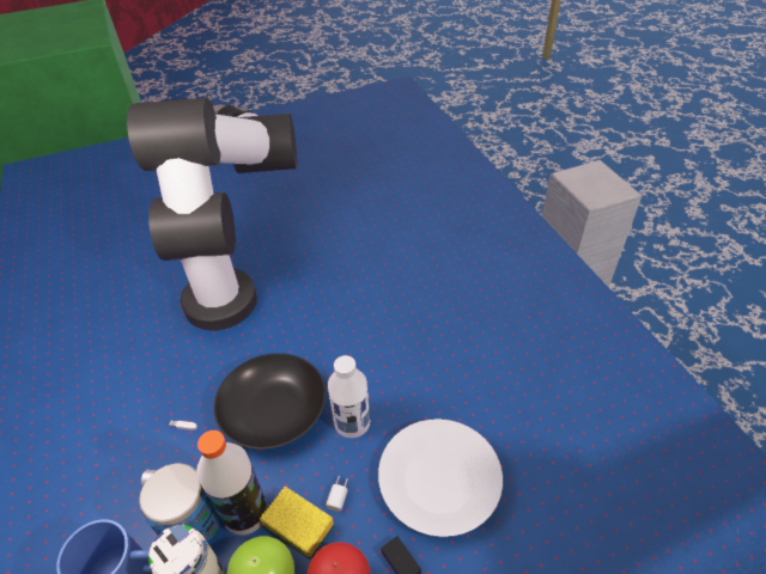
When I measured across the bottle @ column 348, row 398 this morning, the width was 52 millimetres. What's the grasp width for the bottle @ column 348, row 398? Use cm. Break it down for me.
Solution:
Real size = 5.2 cm (given)
So the width is 5.2 cm.
